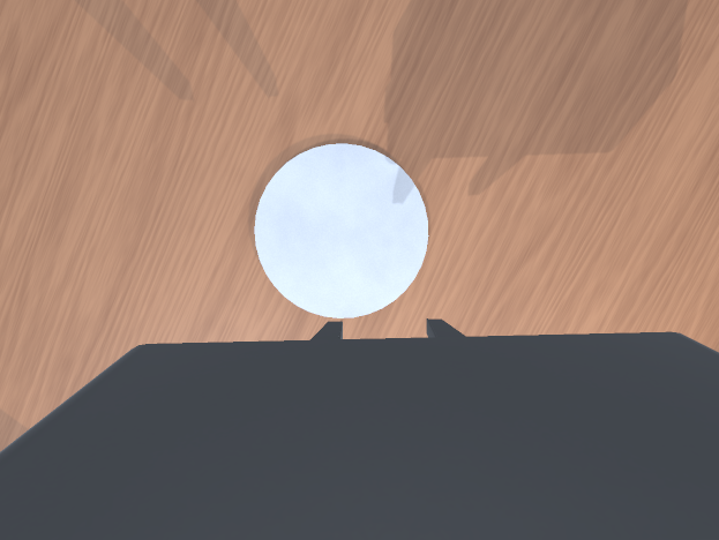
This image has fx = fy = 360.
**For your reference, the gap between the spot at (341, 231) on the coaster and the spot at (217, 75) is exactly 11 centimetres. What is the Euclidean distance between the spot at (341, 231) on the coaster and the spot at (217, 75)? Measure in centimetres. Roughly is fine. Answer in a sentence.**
The 3D distance between the spot at (341, 231) on the coaster and the spot at (217, 75) comes to 11 centimetres.

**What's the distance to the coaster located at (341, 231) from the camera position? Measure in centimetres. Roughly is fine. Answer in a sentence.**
The coaster located at (341, 231) is at a depth of 21 centimetres.

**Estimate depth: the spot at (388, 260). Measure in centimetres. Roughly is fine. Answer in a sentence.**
The camera depth at the spot at (388, 260) is 21 centimetres.

